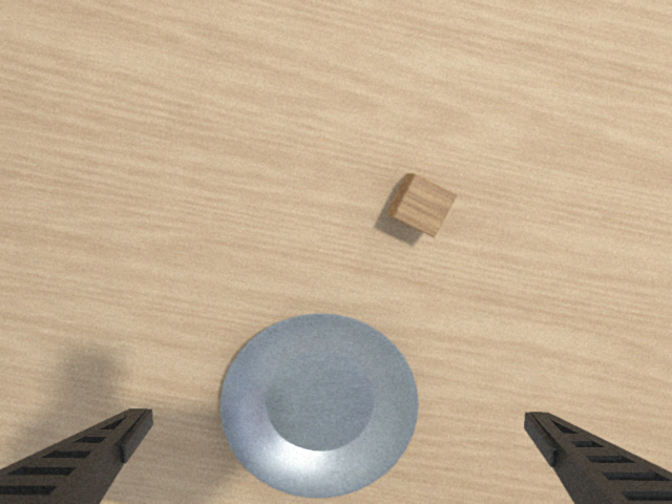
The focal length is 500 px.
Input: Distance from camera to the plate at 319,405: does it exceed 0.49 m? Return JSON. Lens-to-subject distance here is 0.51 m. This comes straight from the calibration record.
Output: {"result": true}
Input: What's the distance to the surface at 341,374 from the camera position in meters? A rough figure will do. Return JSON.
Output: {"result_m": 0.51}
